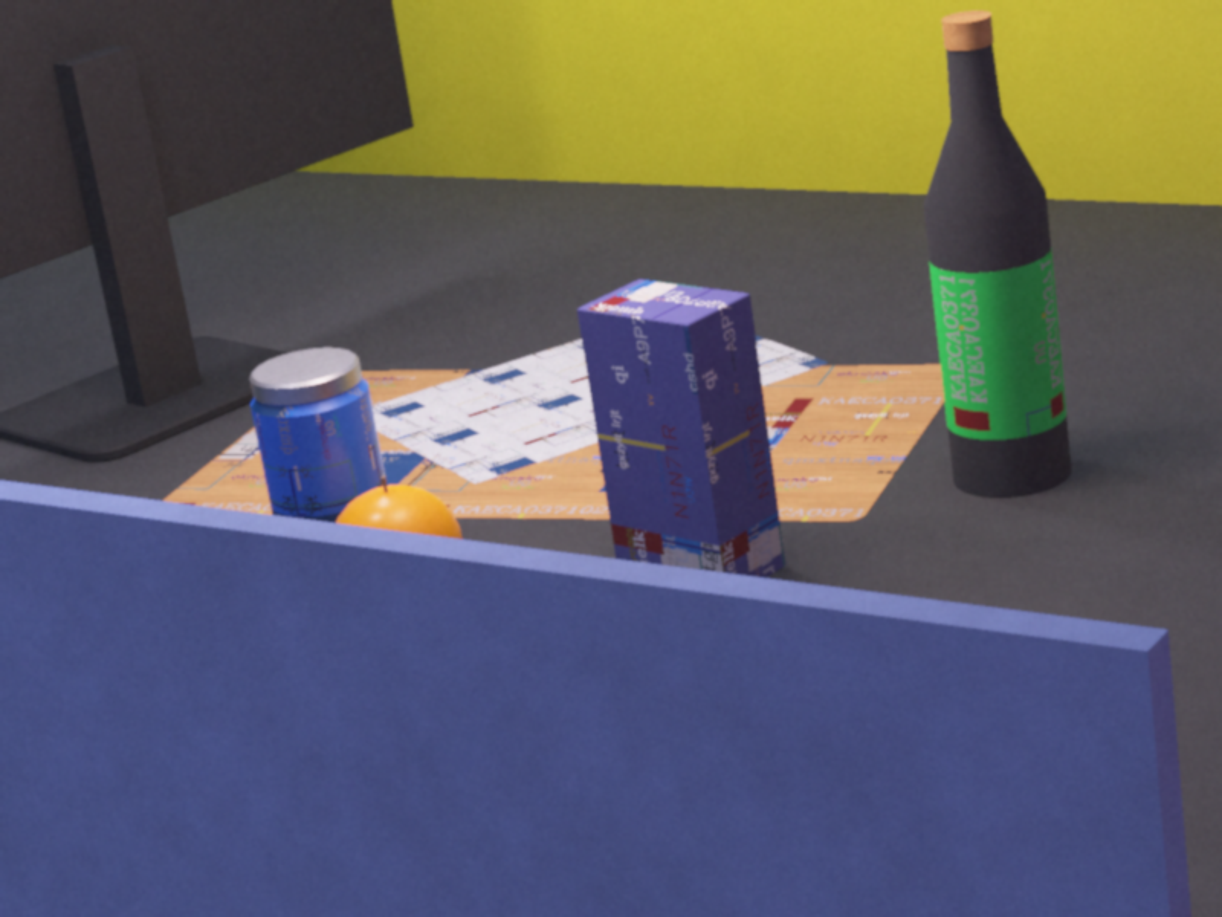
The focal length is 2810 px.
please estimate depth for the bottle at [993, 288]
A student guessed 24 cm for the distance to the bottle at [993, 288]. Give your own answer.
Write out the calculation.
True size ≈ 30.6 cm
Opposite edges: (966, 13), (1013, 496)
Size in the image = √((1013 − 966)² + (496 − 13)²) = 485 px
Distance = focal length × true size ÷ size in the image = 2810 × 30.6 ÷ 485 = 177.3 cm
